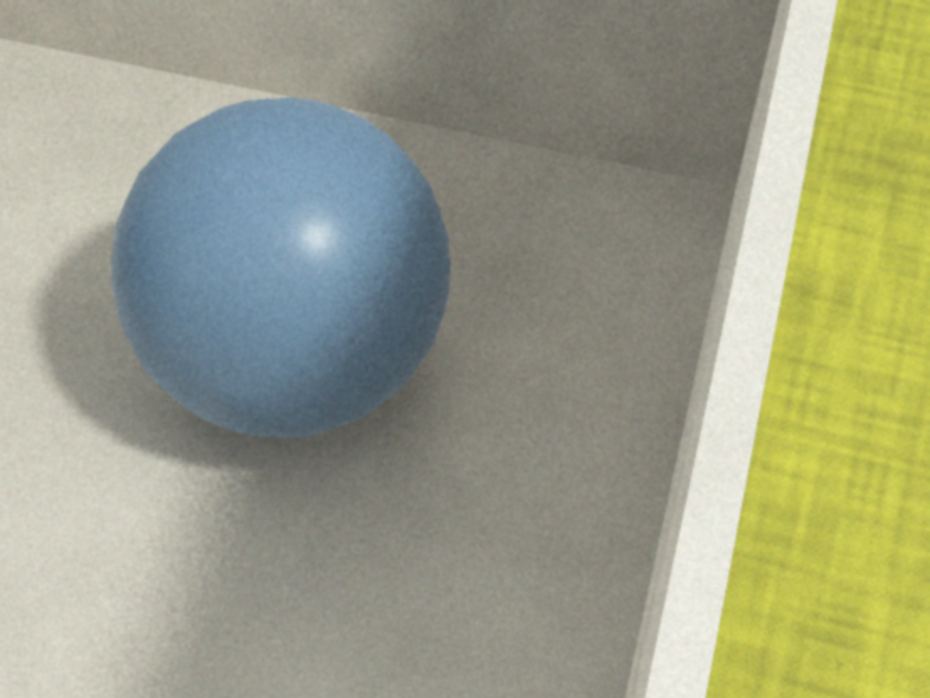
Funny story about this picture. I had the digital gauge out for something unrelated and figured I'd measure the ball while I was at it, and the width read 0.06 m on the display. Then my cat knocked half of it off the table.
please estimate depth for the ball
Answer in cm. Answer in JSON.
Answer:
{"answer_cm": 32.3}
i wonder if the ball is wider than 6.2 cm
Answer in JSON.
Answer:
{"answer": false}
